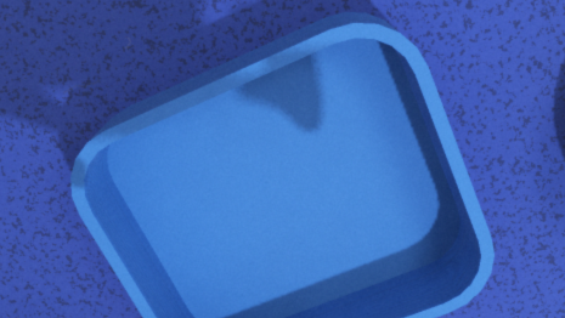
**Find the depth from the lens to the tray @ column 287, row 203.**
Estimated at 11.2 inches.

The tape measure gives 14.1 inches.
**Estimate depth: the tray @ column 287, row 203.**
14.1 inches from the camera.

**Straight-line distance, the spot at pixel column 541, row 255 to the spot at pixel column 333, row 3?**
Straight line: 7.9 inches.

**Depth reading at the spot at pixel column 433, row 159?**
13.7 inches from the camera.

